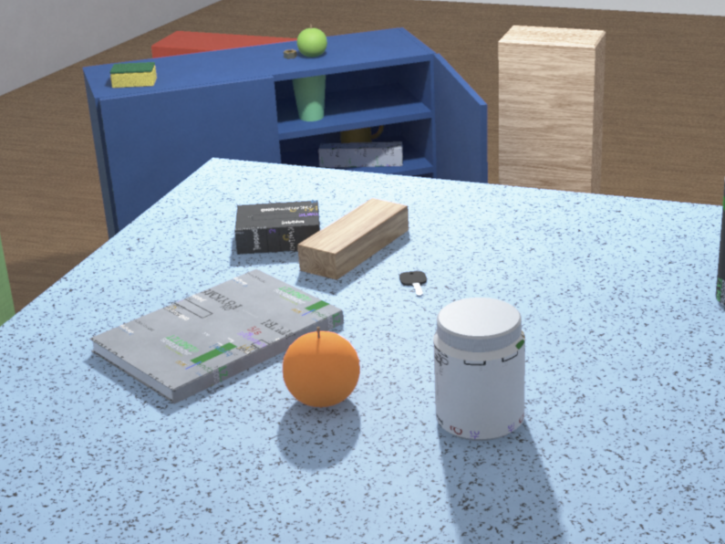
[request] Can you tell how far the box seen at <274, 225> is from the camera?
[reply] 138.7 cm
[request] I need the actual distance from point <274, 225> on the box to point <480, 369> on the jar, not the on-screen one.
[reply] 43.9 cm
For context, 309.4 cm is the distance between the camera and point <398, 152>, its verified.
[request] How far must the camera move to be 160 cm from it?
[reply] 149.4 cm
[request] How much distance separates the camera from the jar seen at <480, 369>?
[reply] 107.3 cm
